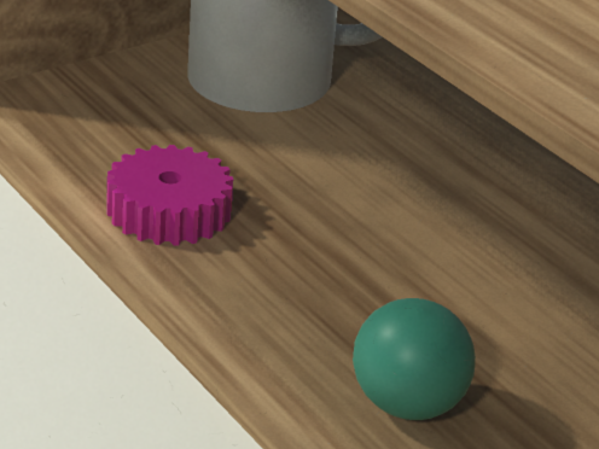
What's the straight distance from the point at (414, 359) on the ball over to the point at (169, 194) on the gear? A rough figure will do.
roughly 0.15m
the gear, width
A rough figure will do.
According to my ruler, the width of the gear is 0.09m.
0.09m
